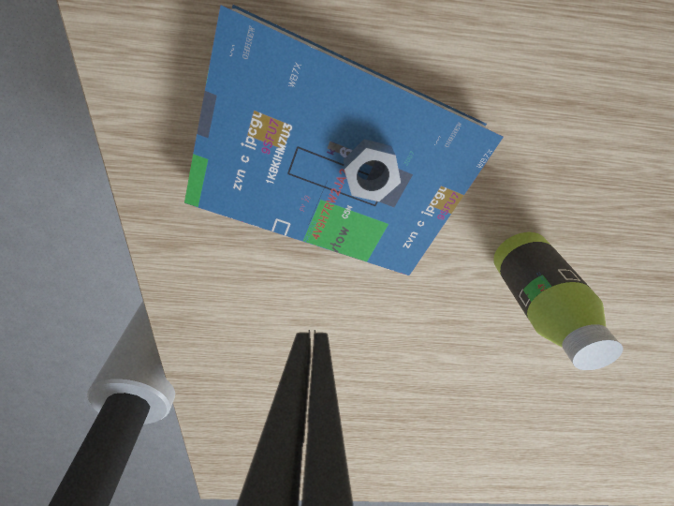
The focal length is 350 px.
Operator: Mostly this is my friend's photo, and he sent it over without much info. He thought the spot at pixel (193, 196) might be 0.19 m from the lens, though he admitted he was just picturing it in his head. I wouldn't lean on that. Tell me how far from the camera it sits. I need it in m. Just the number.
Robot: 0.245
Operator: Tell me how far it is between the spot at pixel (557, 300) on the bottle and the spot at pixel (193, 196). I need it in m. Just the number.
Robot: 0.261
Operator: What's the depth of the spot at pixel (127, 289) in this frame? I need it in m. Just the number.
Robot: 1.426
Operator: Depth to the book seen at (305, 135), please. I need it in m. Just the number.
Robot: 0.222
